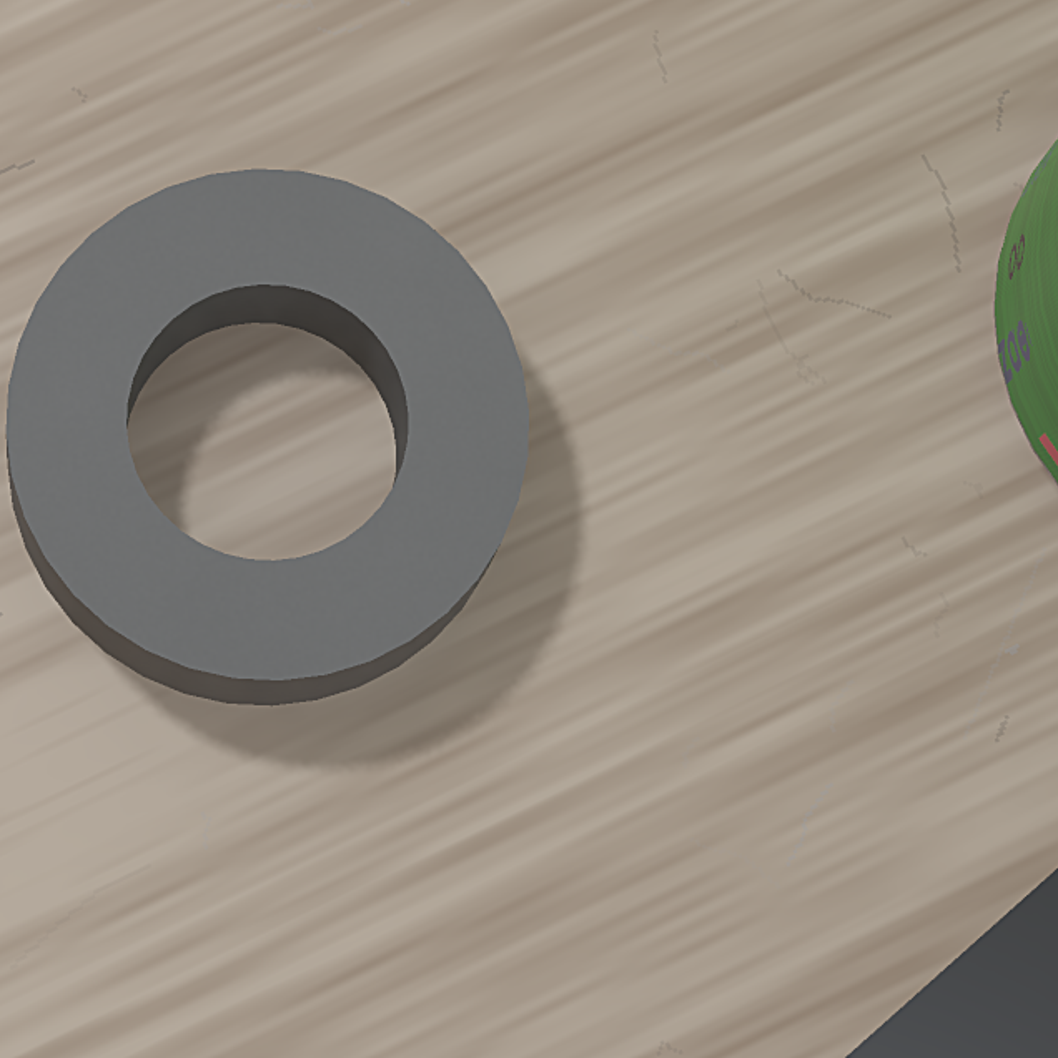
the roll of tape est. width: 5.9 centimetres
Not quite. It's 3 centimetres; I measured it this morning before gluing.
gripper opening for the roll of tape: 3 centimetres
